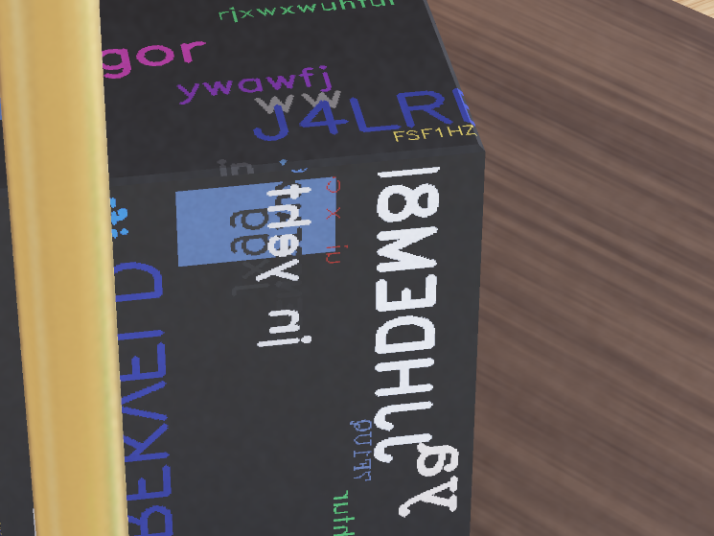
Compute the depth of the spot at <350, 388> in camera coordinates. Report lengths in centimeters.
39.6 cm

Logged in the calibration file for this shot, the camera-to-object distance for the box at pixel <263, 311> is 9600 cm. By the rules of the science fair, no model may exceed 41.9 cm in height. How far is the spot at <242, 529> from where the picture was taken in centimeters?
40.8 cm

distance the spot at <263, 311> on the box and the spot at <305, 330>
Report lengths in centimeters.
0.7 cm

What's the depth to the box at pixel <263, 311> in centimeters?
9600 cm can't be right. It looks like about 38.5 cm.

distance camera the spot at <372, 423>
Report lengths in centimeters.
40 cm

